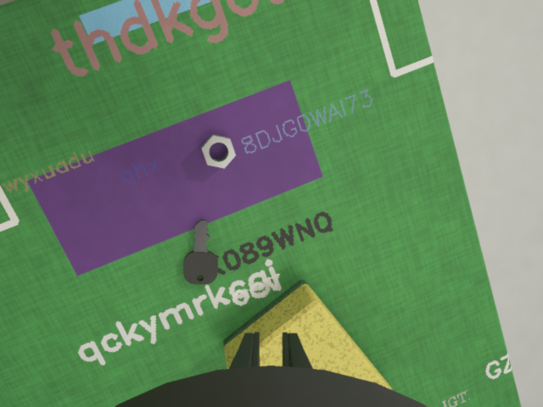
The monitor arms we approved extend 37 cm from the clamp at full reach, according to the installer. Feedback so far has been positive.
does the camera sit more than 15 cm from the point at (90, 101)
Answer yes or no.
Yes
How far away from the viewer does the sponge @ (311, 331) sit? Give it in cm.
25 cm
